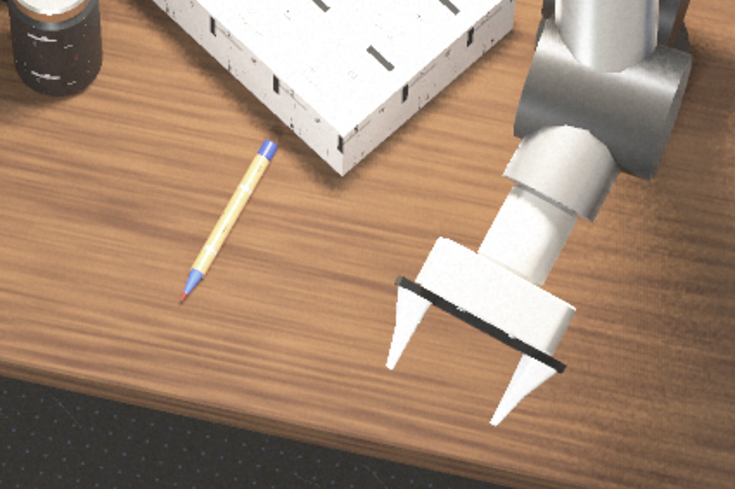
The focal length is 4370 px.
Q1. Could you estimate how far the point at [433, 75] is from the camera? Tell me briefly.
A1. 2.92 m.

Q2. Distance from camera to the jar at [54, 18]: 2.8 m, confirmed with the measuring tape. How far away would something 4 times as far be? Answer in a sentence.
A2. Going by the figure you gave, it's 11.2 m.

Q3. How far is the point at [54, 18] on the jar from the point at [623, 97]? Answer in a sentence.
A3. It comes to 0.45 m.

